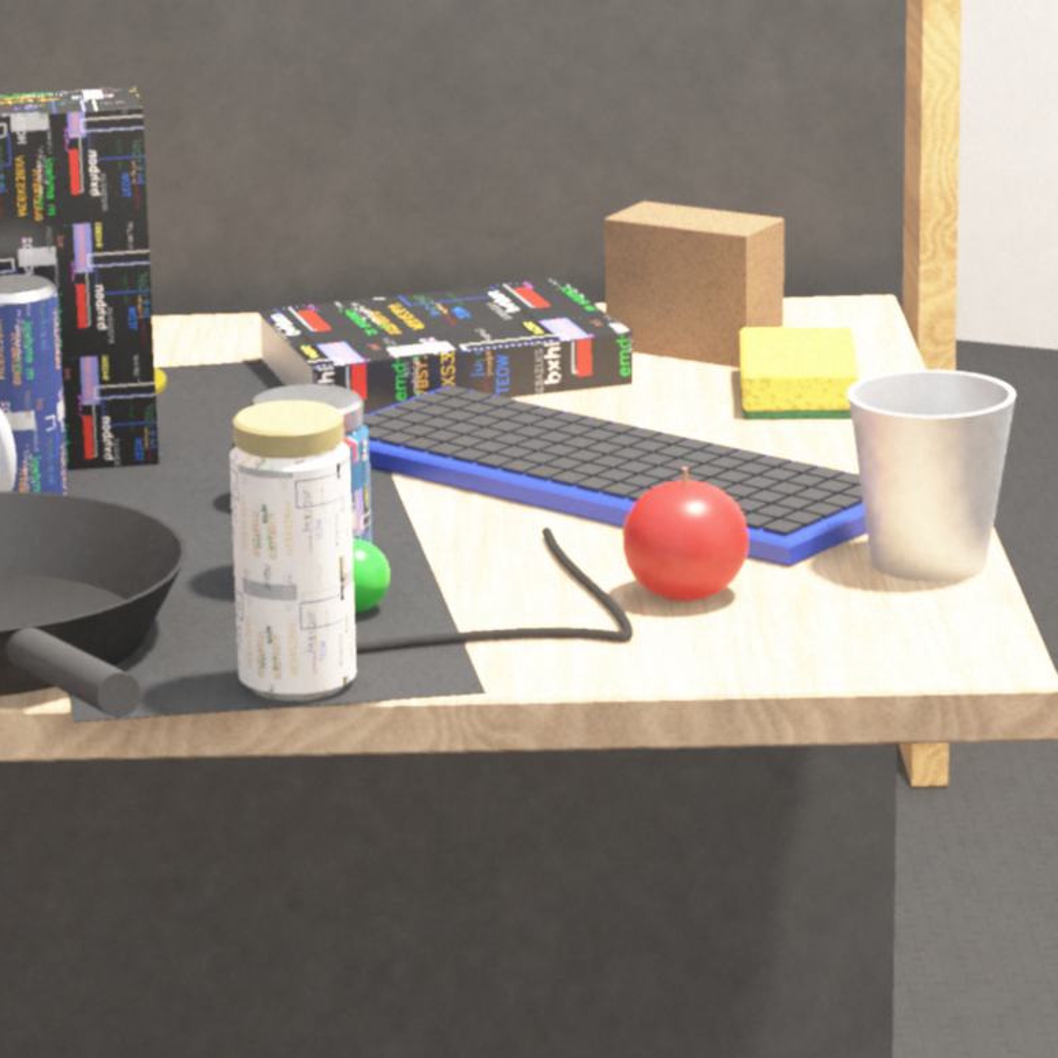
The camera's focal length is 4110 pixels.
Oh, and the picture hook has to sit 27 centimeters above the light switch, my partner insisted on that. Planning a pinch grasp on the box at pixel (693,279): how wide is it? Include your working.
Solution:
Distance ≈ 269.4 cm
Endpoints: (606, 274), (782, 295)
Size in pixels = √((782 - 606)² + (295 - 274)²) = 177 px
Real size = distance × size in pixels / focal length = 269.4 × 177 / 4110 = 11.6 cm
